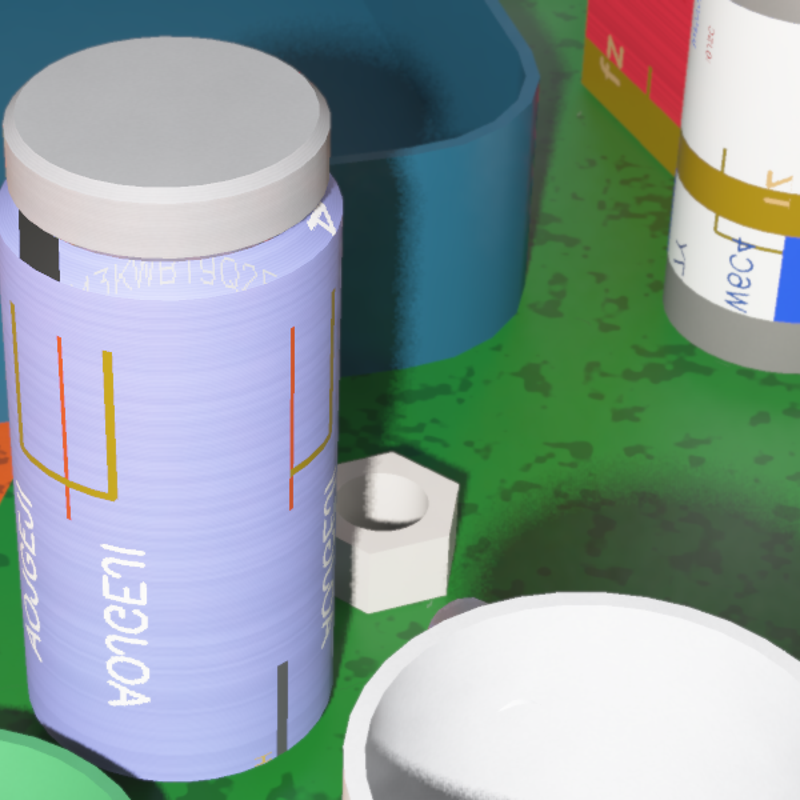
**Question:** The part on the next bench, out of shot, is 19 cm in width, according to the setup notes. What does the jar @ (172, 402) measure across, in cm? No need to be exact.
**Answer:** 6

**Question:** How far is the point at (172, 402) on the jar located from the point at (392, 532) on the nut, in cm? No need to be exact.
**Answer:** 11

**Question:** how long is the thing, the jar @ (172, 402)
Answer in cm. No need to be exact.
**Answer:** 15

